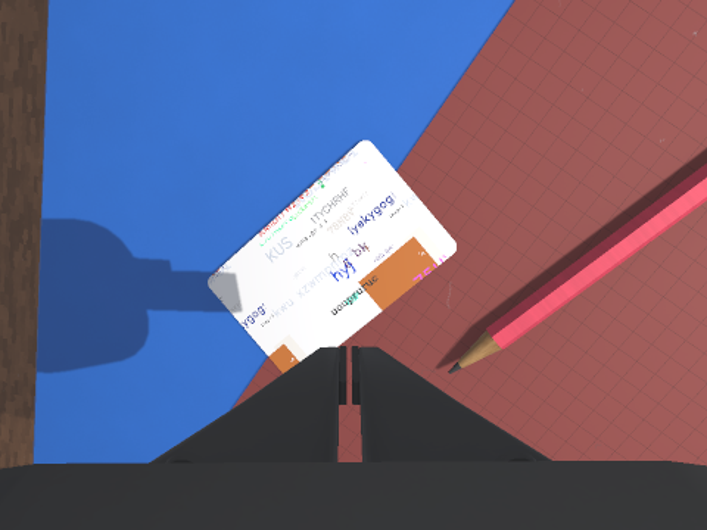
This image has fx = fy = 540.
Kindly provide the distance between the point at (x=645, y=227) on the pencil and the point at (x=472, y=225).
5.7 centimeters
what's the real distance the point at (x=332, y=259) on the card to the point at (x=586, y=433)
11.7 centimeters
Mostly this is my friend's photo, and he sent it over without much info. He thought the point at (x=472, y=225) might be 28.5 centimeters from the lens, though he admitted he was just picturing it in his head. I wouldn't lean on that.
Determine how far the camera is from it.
19.9 centimeters
